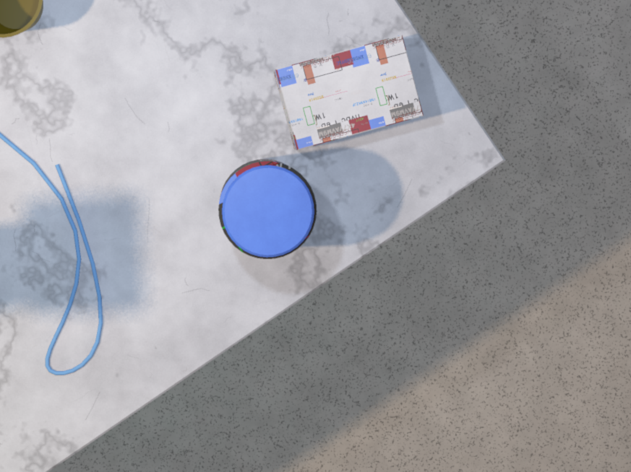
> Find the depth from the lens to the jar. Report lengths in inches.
The depth is 47.1 inches.
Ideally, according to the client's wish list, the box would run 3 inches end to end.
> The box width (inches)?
About 2.9 inches across.
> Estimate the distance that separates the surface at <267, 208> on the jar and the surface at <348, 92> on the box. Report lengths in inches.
It comes to 5.6 inches.
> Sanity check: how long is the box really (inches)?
Looks like 4.7 inches.
